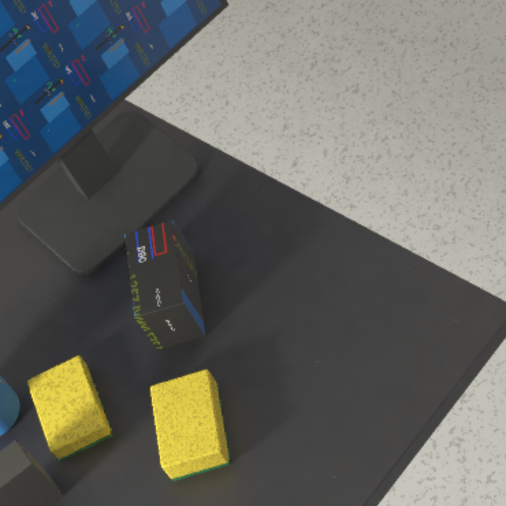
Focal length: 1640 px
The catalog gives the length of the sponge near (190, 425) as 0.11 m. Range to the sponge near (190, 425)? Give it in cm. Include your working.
True size = 11.0 cm (given)
Opposite edges: (181, 378), (197, 473)
Apparent size = √((197 - 181)² + (473 - 378)²) = 96 px
Distance from the camera = focal length × true size / apparent size = 1640 × 11.0 / 96 = 187.9 cm
